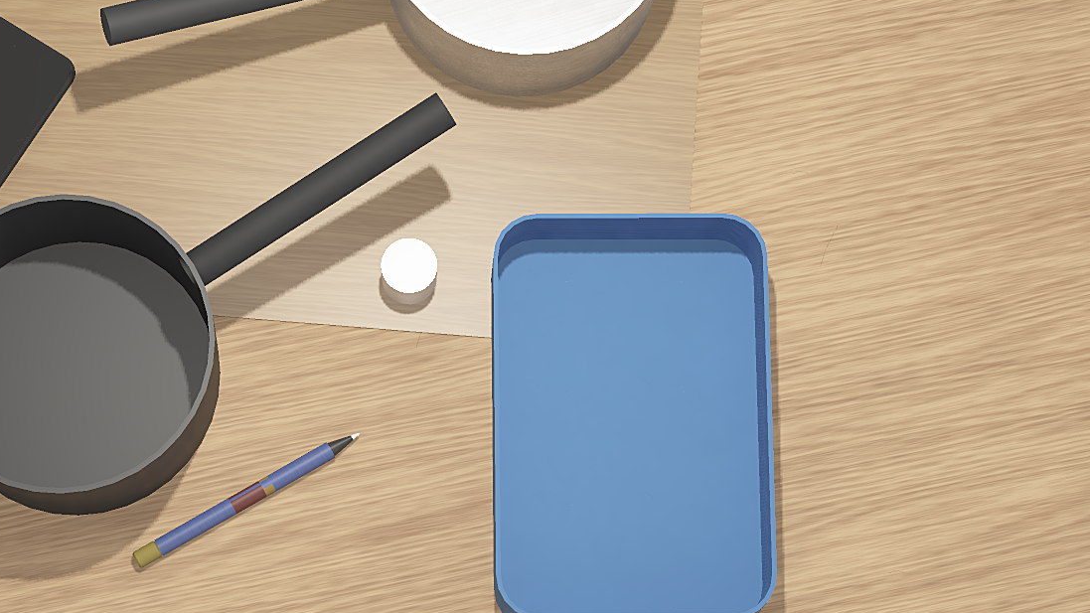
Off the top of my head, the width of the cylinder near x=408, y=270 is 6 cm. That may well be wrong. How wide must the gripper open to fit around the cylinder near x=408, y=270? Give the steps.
Distance ≈ 187.4 cm
Endpoints: (382, 271), (436, 271)
Apparent span = 436 - 382 = 54 px
Focal length ≈ 3230 px
Actual span = distance × apparent span / focal length = 187.4 × 54 / 3230 = 3.1 cm
